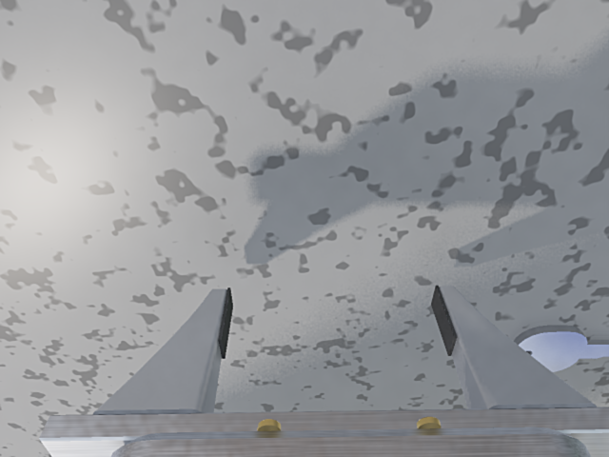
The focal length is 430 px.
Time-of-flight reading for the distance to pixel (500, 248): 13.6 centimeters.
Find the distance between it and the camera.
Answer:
13.6 centimeters.
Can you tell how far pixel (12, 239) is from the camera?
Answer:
13.5 centimeters.
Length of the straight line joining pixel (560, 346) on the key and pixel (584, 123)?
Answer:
9.1 centimeters.
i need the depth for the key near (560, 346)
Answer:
16.2 centimeters.
